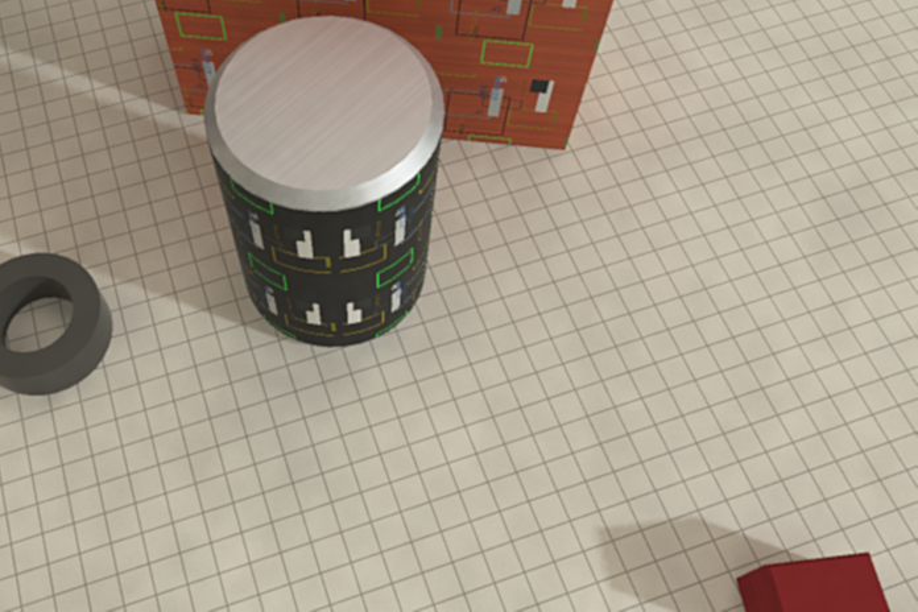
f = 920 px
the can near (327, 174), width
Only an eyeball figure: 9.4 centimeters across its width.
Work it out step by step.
Distance from the camera ~ 28.5 cm
Edges: (216, 169), (435, 193)
Apparent size = sqrt((435 - 216)**2 + (193 - 169)**2) = 220 px
Physical size = distance from the camera * apparent size / focal length = 28.5 * 220 / 920 = 6.8 cm
